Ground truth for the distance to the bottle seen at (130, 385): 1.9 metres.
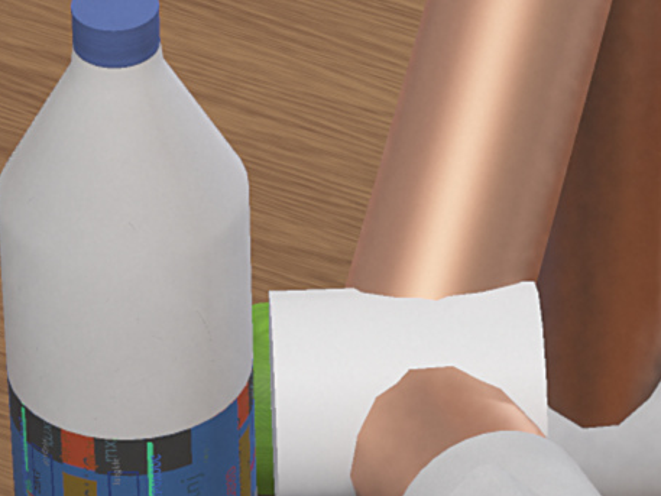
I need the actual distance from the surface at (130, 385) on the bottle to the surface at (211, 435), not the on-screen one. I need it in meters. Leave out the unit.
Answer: 0.04
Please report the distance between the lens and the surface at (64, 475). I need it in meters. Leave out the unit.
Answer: 1.93
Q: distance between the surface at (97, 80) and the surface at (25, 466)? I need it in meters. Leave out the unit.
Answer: 0.17
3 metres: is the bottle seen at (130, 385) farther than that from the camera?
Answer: nope
